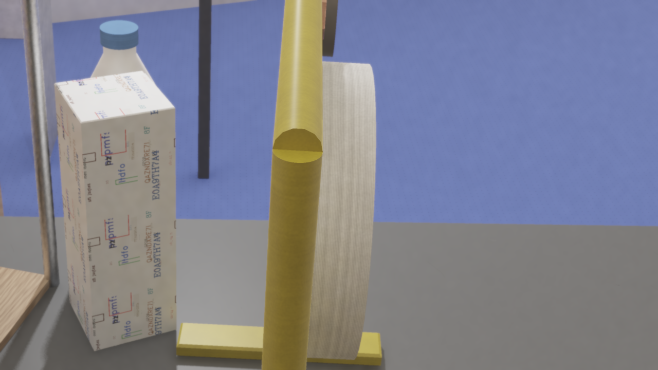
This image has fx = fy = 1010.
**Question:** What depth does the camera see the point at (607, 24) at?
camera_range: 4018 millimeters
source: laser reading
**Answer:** 4018 millimeters

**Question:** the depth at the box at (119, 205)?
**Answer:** about 696 millimeters

